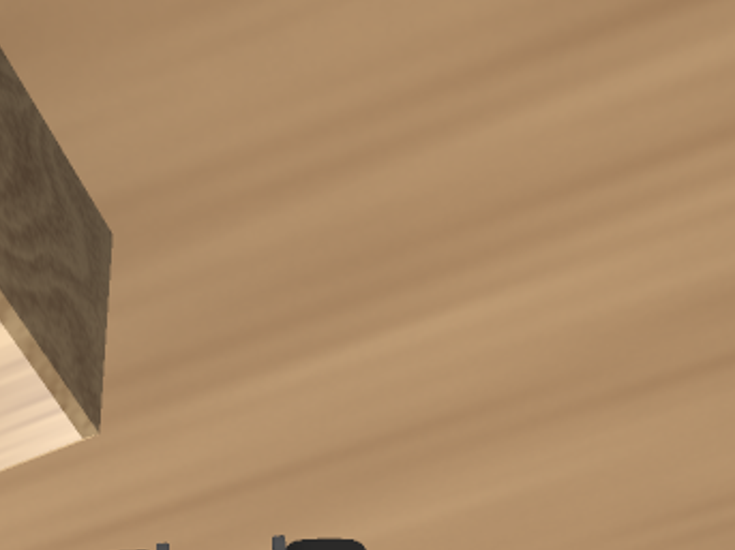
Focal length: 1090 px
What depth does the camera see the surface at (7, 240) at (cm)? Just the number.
6.6
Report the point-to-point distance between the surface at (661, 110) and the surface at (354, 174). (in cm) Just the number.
2.6
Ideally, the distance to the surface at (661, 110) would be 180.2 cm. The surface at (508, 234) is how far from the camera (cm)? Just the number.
9.7
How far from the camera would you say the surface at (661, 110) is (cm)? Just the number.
9.2
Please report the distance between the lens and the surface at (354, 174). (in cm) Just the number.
9.1
